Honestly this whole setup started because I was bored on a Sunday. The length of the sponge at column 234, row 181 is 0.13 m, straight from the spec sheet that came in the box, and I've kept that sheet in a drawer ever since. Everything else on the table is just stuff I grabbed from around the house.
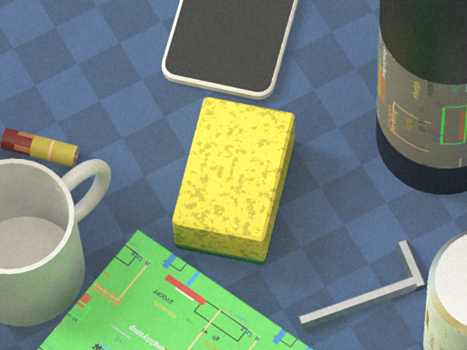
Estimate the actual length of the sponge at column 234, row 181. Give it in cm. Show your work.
Real size = 13.0 cm (as stated)
So the length is 13.0 cm.
